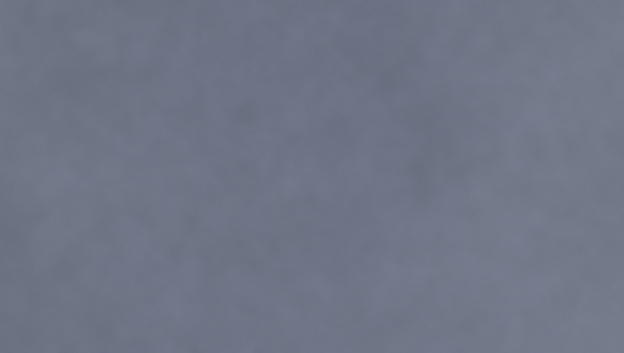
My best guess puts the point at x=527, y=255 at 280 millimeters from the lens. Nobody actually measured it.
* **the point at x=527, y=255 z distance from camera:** 202 millimeters
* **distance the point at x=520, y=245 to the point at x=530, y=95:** 47 millimeters
